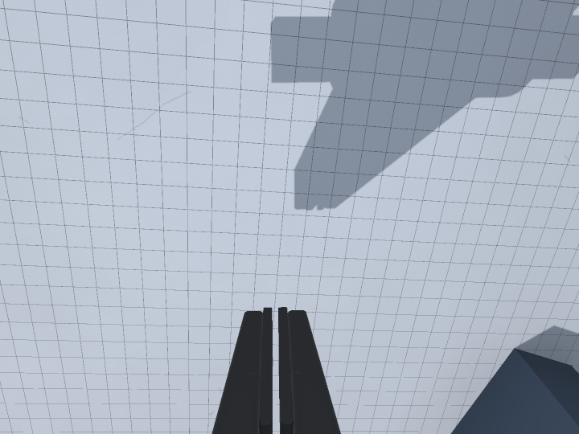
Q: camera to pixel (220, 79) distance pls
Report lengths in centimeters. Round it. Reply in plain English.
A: Pixel (220, 79) sits 14 cm from the camera.
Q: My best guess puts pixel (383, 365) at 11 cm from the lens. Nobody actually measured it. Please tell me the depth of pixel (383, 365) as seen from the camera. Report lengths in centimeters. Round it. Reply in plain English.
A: The depth of pixel (383, 365) is 19 cm.
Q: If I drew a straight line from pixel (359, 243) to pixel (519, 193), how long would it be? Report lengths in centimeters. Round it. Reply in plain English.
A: Measured point to point, pixel (359, 243) and pixel (519, 193) are 6 cm apart.
